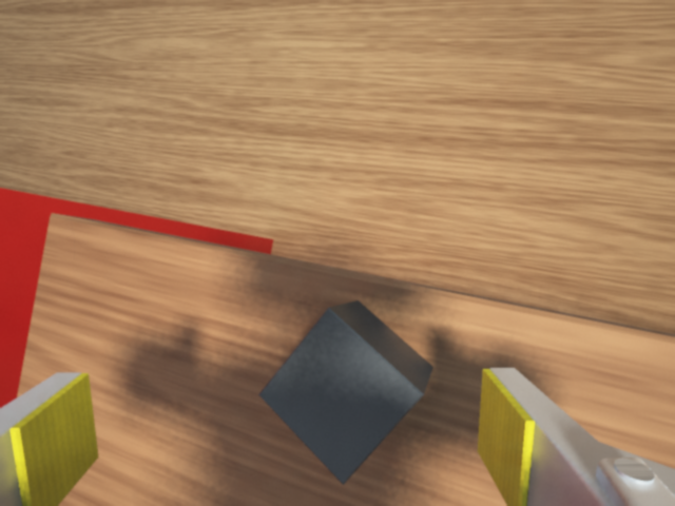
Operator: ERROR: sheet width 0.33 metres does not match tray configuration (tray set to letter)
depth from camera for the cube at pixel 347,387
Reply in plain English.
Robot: 0.12 metres from the camera.
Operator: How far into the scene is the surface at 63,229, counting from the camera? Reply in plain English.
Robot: 0.22 metres from the camera.
